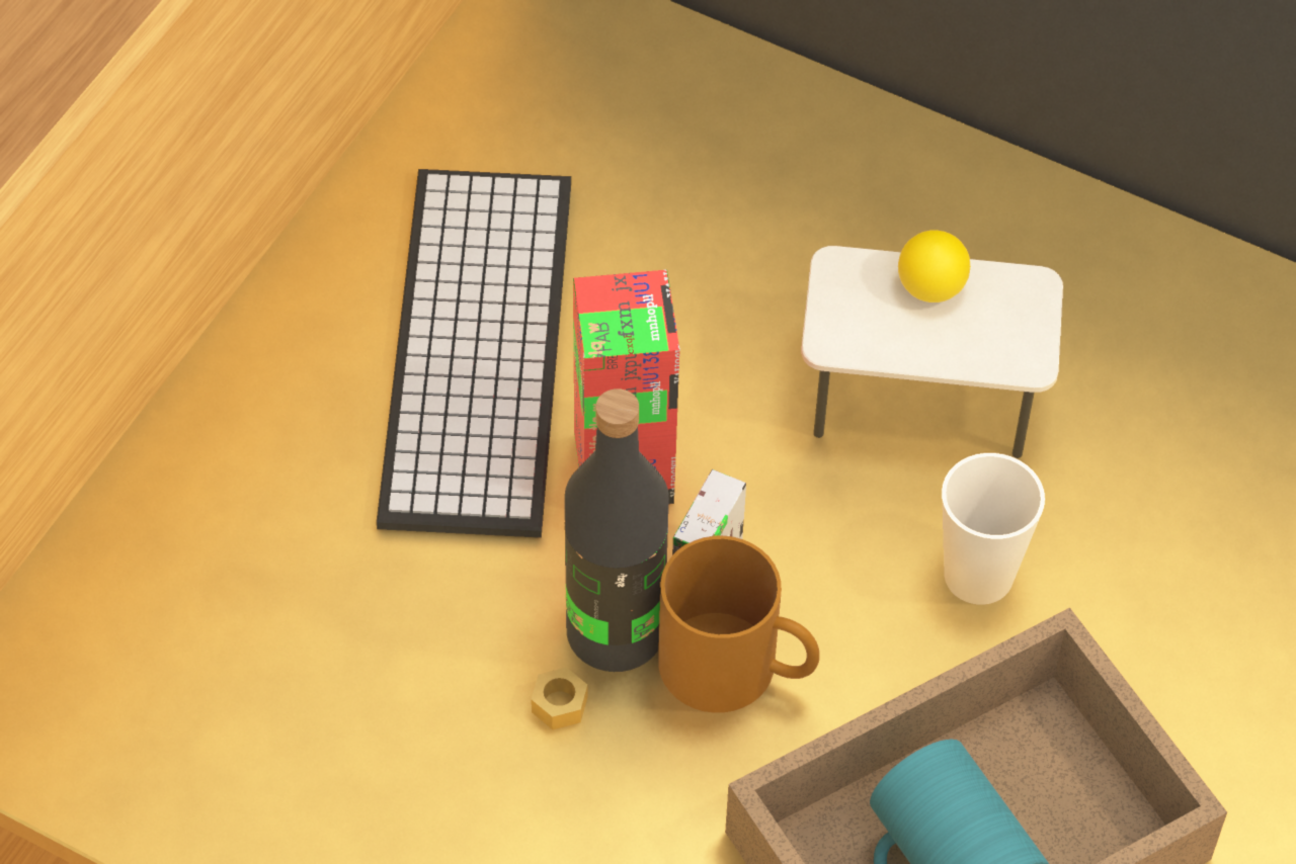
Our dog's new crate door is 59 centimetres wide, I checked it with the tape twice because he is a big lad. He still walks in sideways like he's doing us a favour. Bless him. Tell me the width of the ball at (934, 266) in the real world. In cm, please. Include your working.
Depth ≈ 252.7 cm
Opposite edges: (898, 266), (970, 266)
Size in the image = 970 - 898 = 72 px
Focal length ≈ 3250 px
Actual size = depth * size in the image / focal length = 252.7 * 72 / 3250 = 5.6 cm
